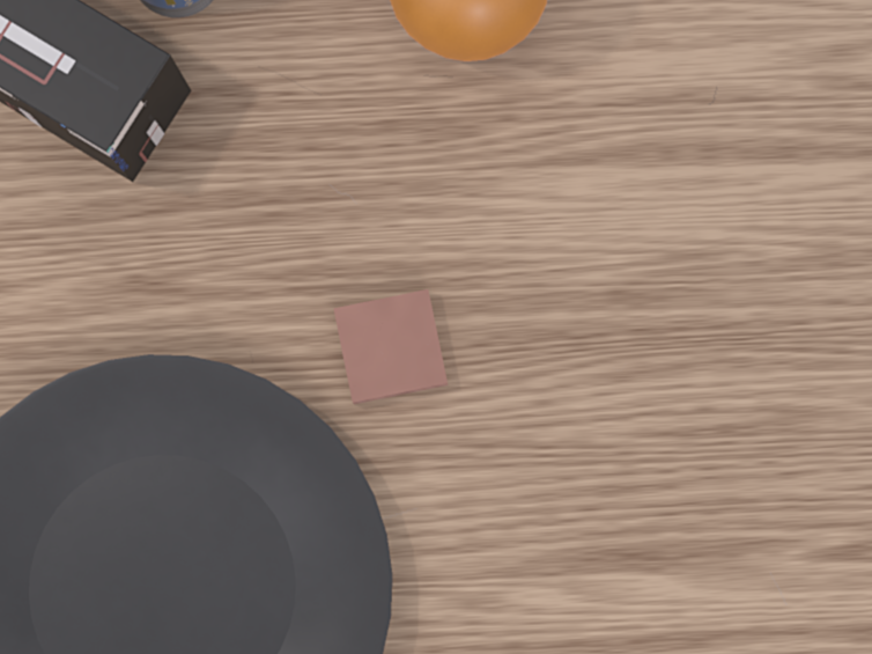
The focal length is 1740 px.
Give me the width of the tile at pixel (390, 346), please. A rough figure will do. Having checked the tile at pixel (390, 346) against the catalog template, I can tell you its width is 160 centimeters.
That 160 centimeters doesn't fit this picture. I'd estimate 5 centimeters.
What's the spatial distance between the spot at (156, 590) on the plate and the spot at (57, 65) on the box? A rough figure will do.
27 centimeters
